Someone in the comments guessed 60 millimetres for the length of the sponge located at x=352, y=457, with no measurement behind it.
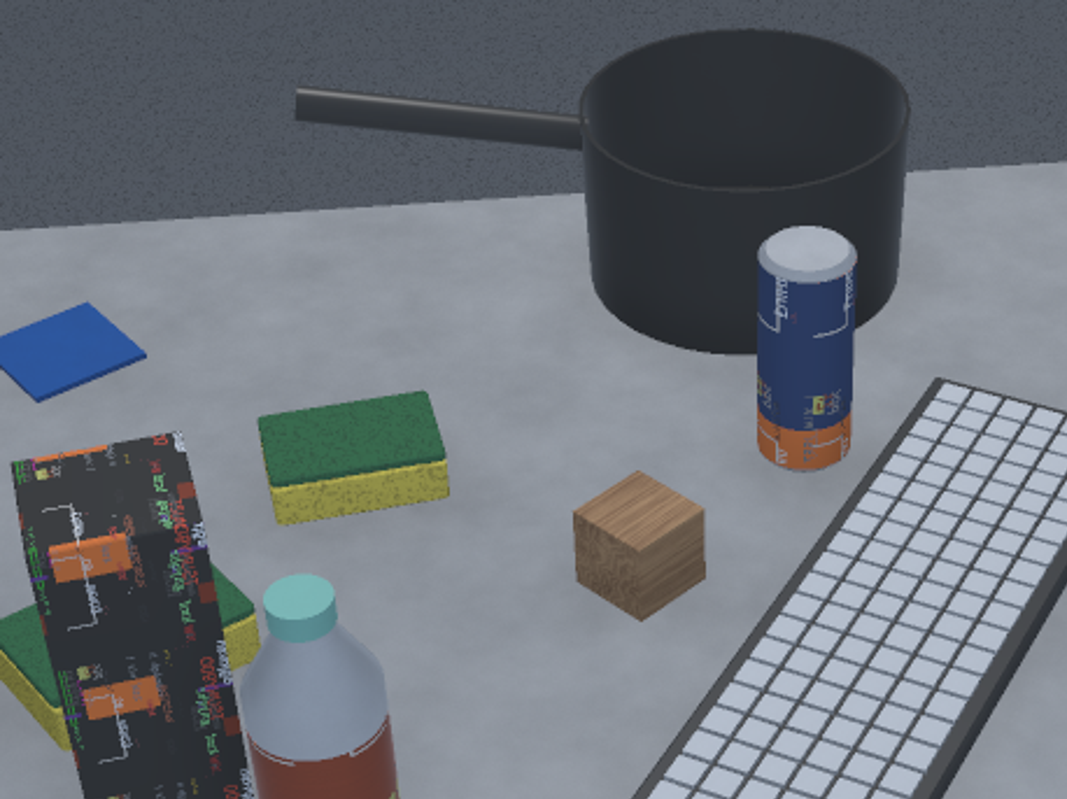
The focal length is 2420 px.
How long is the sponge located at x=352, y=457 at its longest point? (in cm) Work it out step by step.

Depth ≈ 132.1 cm
Opposite edges: (266, 472), (440, 442)
Size in pixels = √((440 − 266)² + (472 − 442)²) = 177 px
Actual size = depth × size in pixels / focal length = 132.1 × 177 / 2420 = 9.7 cm
